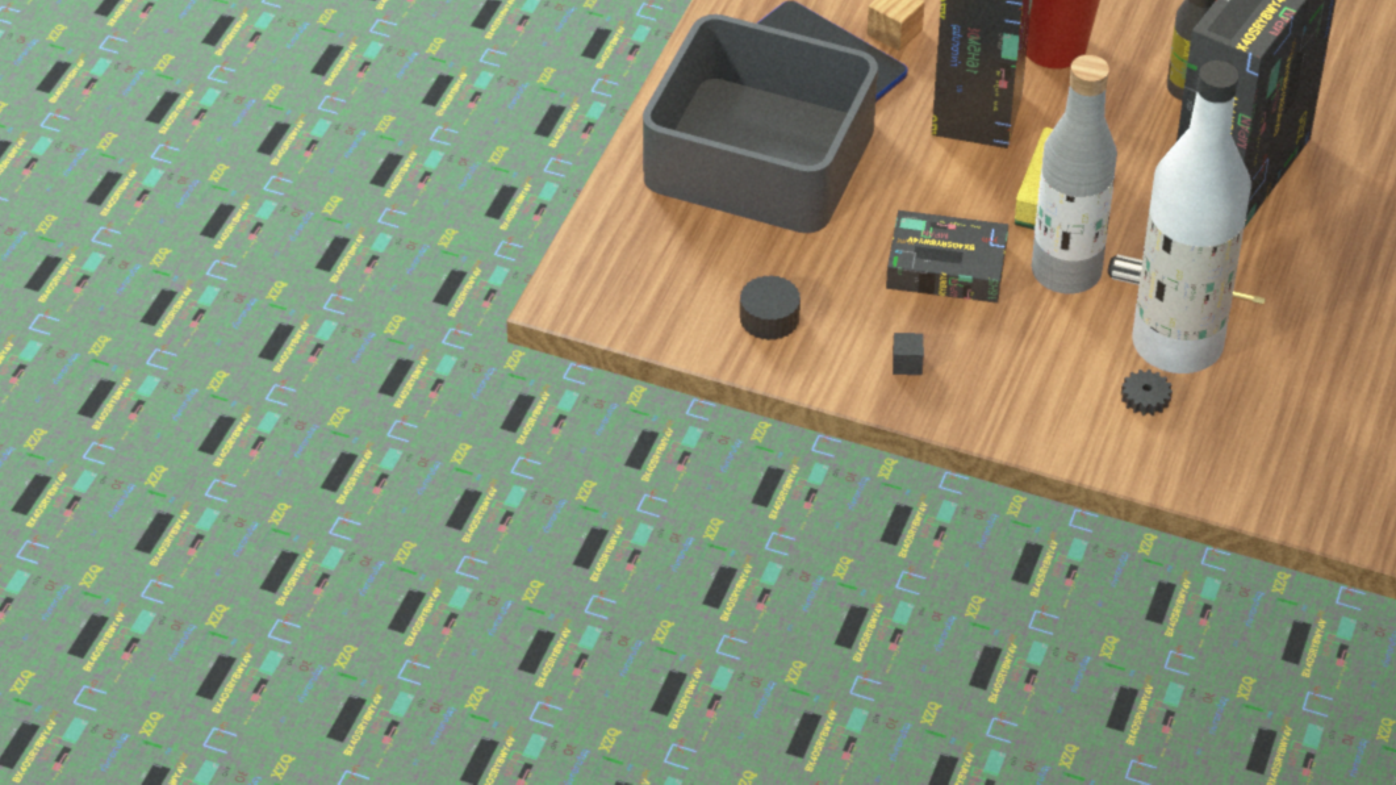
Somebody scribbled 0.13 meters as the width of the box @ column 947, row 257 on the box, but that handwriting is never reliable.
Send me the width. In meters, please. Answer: Approximately 0.09 meters.
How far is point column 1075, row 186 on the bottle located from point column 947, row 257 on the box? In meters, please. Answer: Approximately 0.14 meters.
